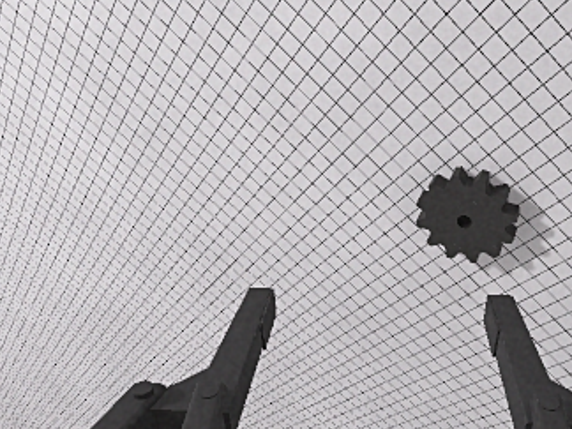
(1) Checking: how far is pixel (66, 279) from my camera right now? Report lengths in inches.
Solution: 15.8 in
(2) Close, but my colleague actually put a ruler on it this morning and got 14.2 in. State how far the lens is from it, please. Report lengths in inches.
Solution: 14.2 in
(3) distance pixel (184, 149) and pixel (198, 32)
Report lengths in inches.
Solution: 2.2 in
